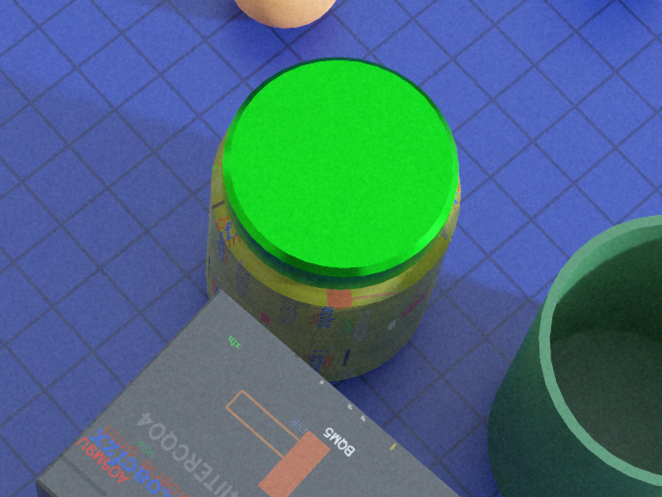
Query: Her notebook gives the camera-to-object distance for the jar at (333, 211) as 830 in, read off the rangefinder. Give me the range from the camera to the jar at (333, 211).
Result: Roughly 24.1 in. The 830 in figure must have the wrong number or unit.
